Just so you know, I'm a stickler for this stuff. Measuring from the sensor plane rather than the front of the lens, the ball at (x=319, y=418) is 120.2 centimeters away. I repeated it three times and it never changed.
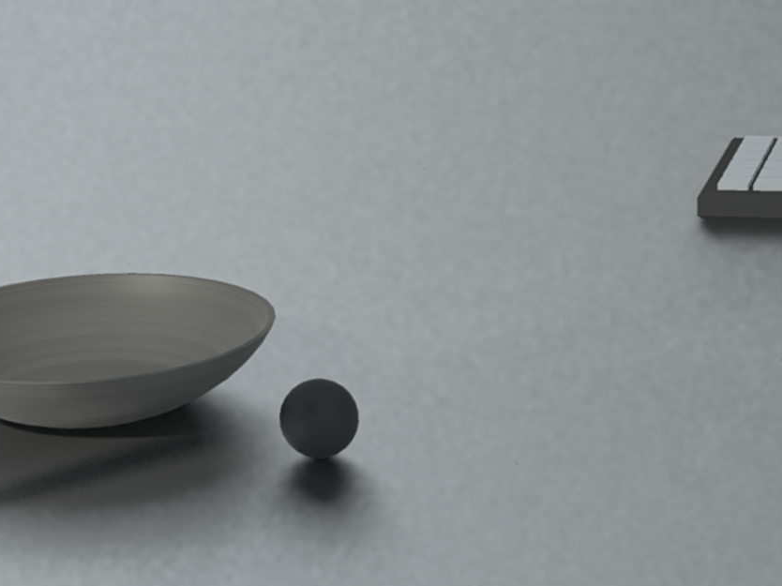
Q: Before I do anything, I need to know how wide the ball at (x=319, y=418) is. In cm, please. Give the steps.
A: Distance ≈ 120.2 cm (given)
Opposite edges: (279, 418), (358, 418)
Span in the image = 358 − 279 = 79 px
Focal length ≈ 2930 px
Actual span = distance × span in the image ÷ focal length = 120.2 × 79 ÷ 2930 = 3.2 cm
